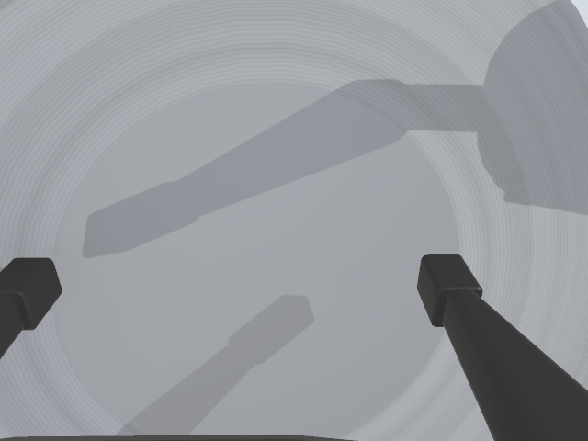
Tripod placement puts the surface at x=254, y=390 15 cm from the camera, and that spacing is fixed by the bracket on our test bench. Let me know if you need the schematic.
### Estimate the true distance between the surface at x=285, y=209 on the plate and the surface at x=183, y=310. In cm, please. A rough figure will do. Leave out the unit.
4

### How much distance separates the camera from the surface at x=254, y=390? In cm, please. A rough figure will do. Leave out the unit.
15

